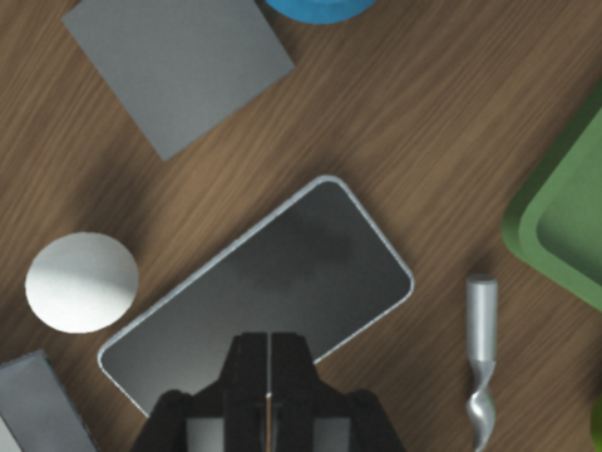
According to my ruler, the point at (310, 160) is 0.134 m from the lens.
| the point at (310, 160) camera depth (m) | 0.134 |
